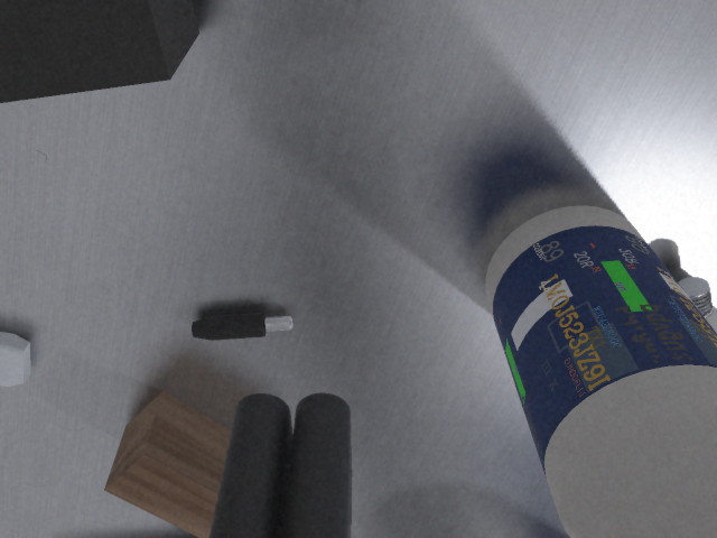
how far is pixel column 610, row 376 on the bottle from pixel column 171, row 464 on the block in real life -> My estimate is 172 millimetres.
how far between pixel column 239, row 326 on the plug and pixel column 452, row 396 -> Straight line: 100 millimetres.
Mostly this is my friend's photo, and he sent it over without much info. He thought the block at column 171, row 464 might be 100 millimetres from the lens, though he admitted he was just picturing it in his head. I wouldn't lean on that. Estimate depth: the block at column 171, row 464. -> Looks like 265 millimetres.
